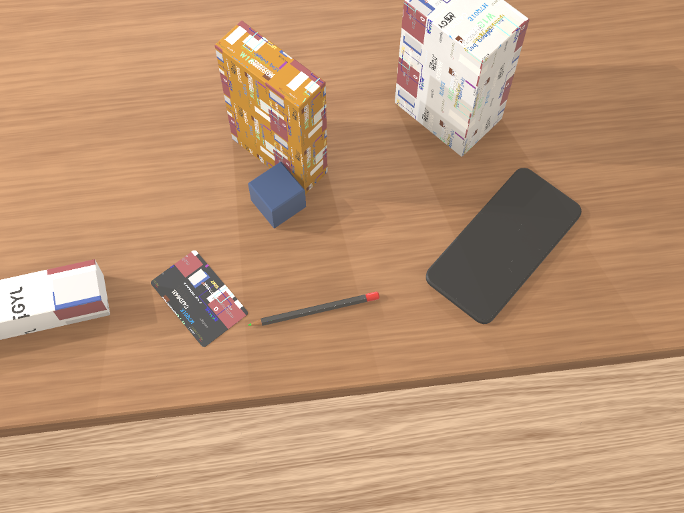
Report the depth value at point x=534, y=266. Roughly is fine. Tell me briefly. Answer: Roughly 38 in from the viewpoint.
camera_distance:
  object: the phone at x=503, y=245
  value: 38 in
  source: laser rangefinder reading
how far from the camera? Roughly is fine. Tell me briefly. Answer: No need to estimate: it's 38 in.
